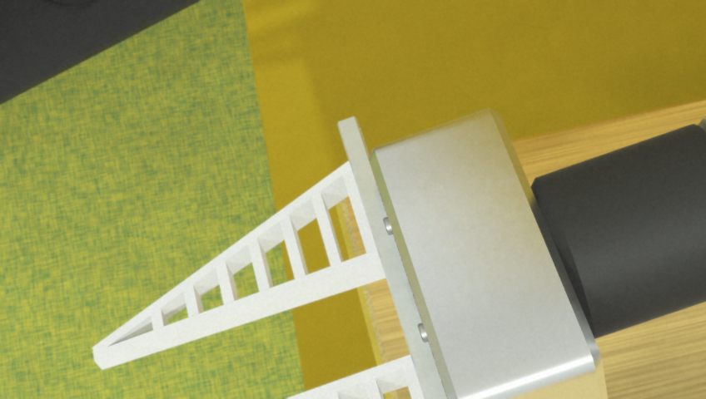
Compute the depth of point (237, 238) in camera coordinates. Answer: About 145.7 cm.
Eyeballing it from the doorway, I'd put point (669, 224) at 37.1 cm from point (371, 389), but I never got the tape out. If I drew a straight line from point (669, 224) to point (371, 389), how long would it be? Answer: About 8.6 cm.
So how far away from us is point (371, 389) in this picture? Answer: About 32.5 cm.
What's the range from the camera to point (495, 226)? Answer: About 32.2 cm.
